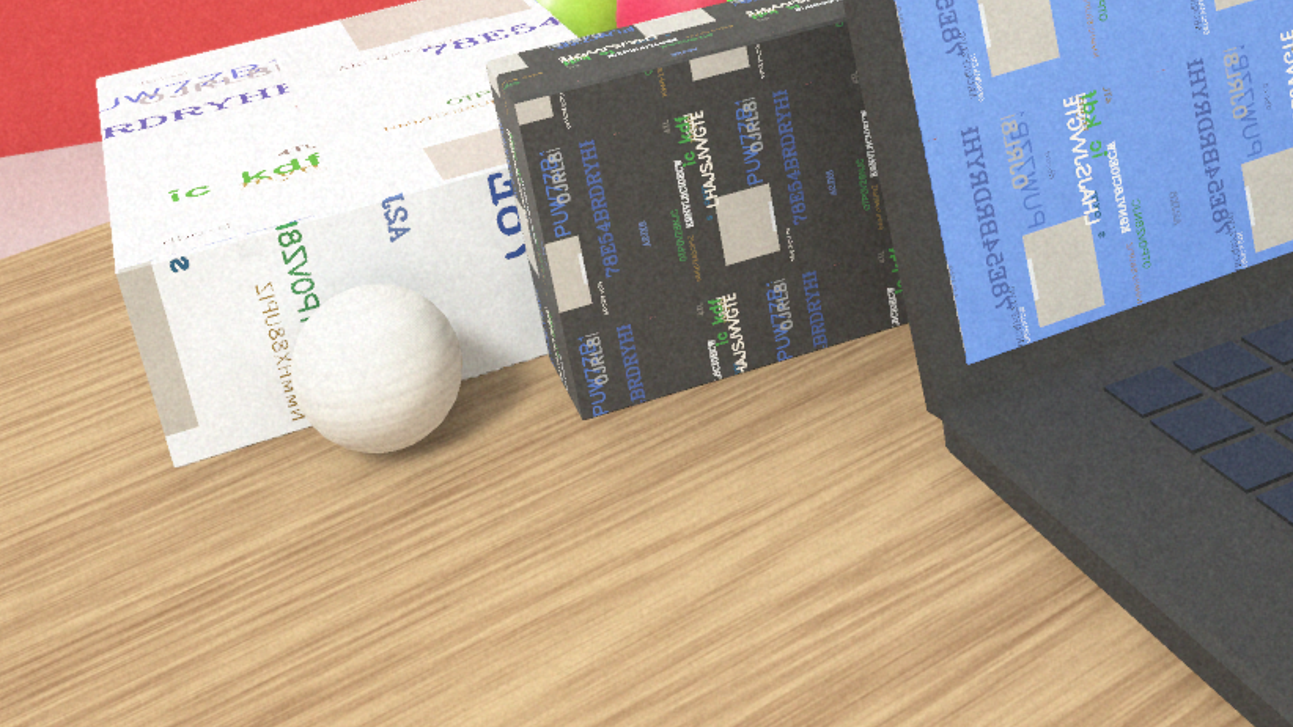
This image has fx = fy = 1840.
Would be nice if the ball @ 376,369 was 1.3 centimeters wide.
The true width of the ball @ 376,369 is 4.1 centimeters.
